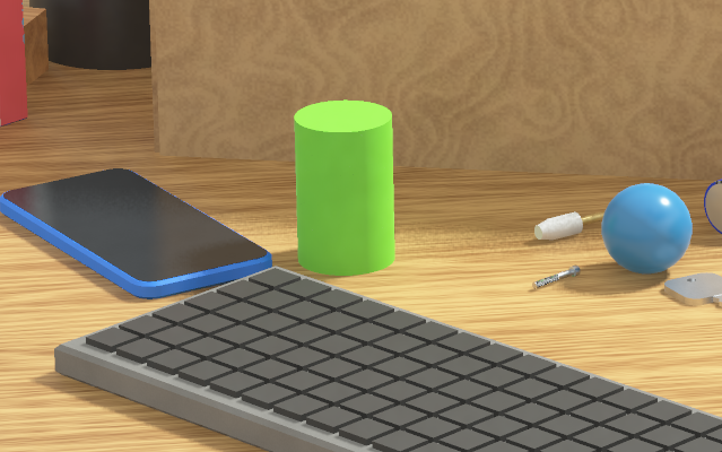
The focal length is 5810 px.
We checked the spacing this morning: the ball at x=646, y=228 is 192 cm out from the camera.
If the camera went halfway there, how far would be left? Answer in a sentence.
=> It works out to 96 cm.
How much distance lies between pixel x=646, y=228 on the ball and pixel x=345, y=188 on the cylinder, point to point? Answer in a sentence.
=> I get 10 cm.
